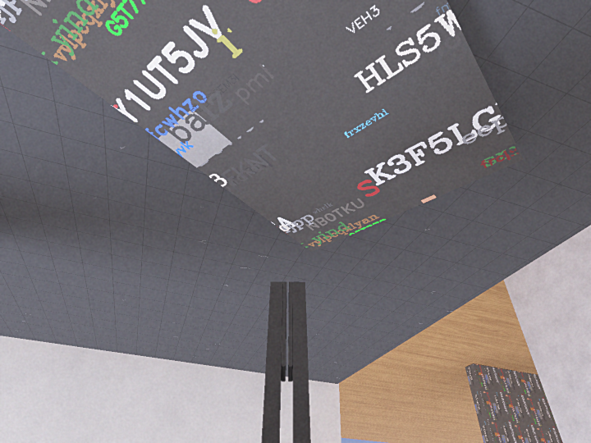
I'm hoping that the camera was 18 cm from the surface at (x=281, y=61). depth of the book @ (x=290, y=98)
Approx. 16.6 cm.

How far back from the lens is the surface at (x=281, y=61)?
Approx. 15.3 cm.

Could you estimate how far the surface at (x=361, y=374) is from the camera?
Approx. 253.6 cm.

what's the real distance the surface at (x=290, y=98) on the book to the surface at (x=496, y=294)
Approx. 174.4 cm.

